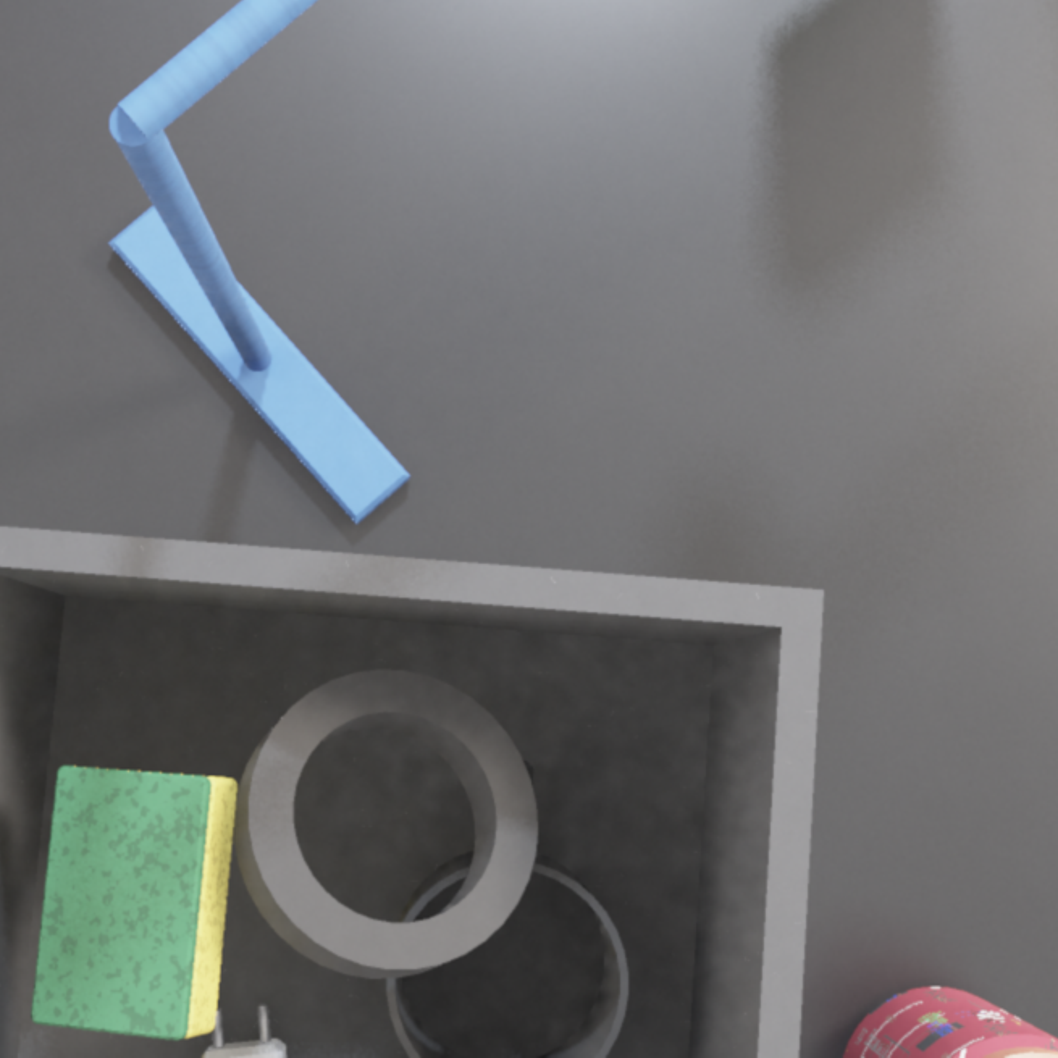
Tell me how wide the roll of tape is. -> 111 millimetres
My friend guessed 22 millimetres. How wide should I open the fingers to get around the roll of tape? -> 111 millimetres
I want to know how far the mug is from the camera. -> 783 millimetres
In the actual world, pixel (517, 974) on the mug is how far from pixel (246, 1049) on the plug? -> 113 millimetres
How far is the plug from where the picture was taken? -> 764 millimetres
